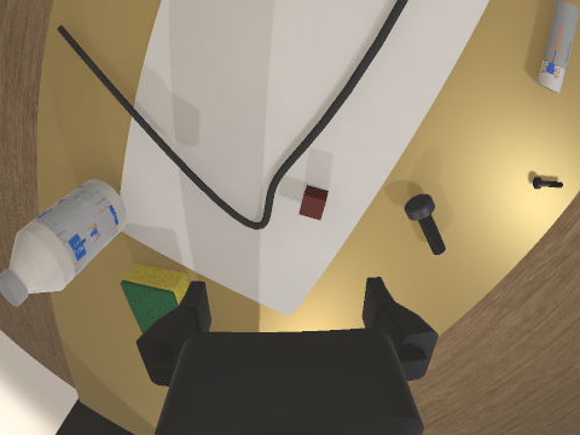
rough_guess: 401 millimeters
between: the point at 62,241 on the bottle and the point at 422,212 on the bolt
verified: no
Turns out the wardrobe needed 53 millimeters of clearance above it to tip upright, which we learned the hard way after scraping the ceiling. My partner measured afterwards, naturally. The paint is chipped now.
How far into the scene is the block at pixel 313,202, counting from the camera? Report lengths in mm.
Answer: ~238 millimeters.
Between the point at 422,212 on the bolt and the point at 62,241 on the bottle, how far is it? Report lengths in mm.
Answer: ~284 millimeters.
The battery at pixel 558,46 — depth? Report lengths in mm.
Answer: ~143 millimeters.
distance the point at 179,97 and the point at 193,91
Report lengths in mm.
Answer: ~14 millimeters.
